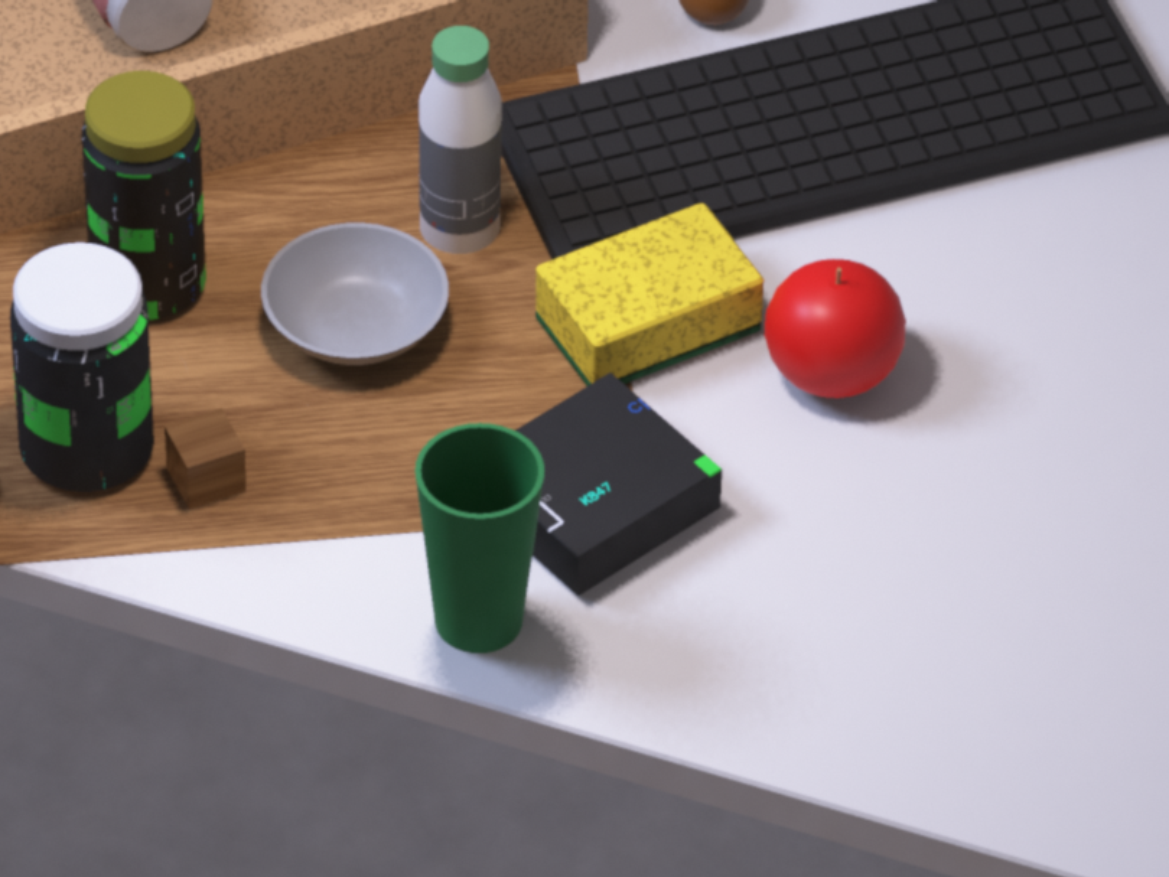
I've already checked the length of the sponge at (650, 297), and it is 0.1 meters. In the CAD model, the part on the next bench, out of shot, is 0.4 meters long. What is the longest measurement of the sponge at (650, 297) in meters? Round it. 0.1
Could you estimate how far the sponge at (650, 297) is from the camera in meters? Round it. 3
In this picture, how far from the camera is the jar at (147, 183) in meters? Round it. 3
